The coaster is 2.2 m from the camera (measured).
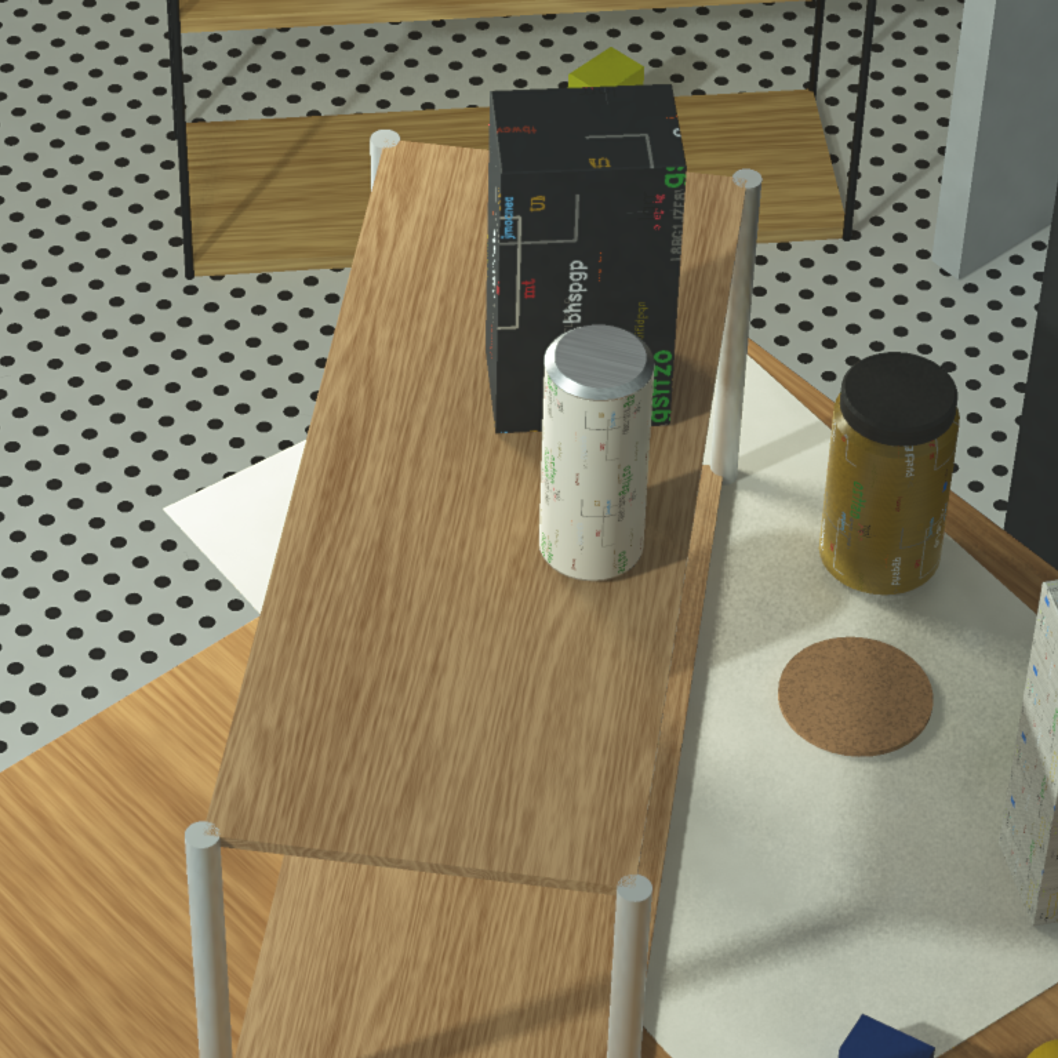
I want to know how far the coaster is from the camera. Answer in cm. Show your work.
Distance from the camera: about 220.0 cm (given)
There's nothing to calculate: the depth is 220.0 cm.
